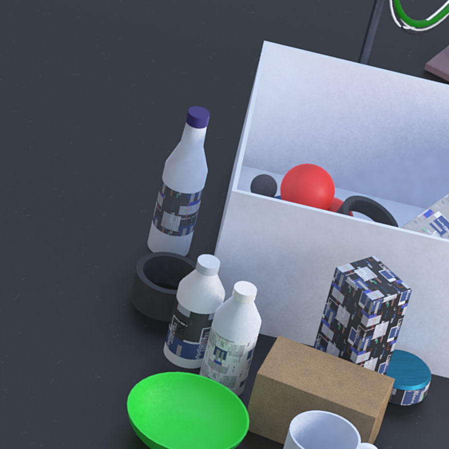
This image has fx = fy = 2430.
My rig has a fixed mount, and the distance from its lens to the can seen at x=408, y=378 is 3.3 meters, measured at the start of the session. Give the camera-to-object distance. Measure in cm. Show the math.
Depth ≈ 330.0 cm (your figure)
No estimate is needed, so the answer is 330.0 cm.
